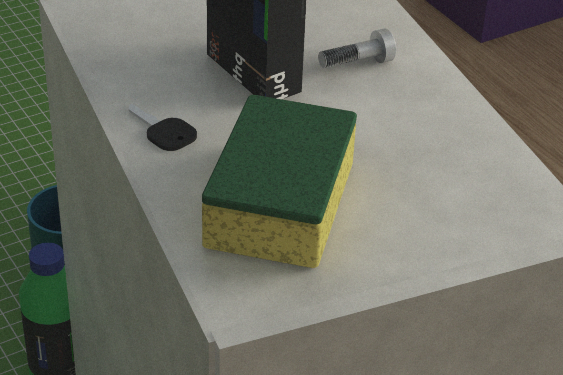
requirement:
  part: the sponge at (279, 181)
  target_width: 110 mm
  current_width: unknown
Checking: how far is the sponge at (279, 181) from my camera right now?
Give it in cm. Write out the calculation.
Physical size ≈ 7.8 cm
Edges: (214, 167), (343, 191)
Size in the image = √((343 − 214)² + (191 − 167)²) = 131 px
Focal length ≈ 1270 px
Distance from the camera = focal length × physical size / size in the image = 1270 × 7.8 / 131 = 75.6 cm
